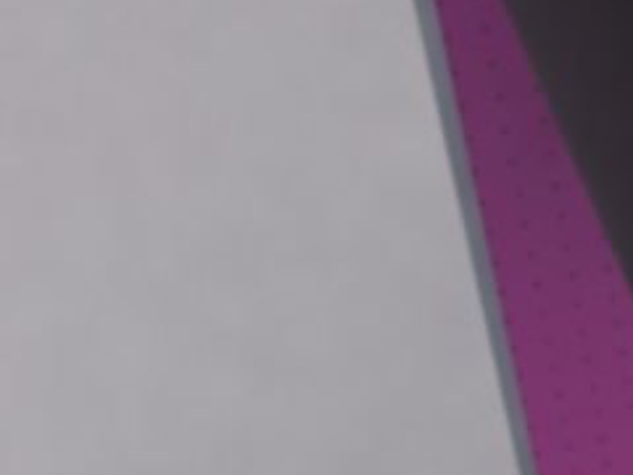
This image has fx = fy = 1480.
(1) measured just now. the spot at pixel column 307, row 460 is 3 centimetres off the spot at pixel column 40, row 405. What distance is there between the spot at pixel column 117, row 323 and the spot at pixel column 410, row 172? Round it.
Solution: I get 3 centimetres.
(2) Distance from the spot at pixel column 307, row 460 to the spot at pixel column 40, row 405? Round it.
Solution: From what you told me, 3 centimetres.
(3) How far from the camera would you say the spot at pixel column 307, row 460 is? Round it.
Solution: The depth is 17 centimetres.
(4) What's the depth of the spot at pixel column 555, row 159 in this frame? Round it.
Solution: Depth: 90 centimetres.
